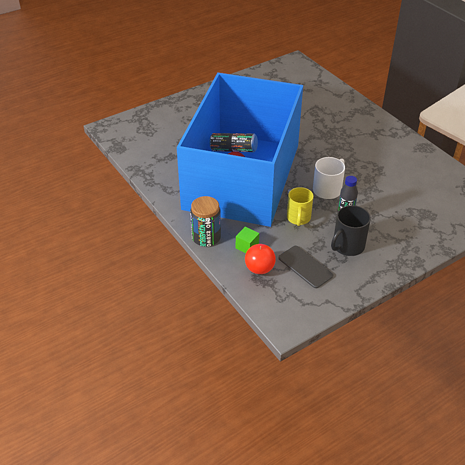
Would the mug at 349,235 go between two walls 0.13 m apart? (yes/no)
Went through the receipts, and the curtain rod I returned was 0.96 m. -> Yes
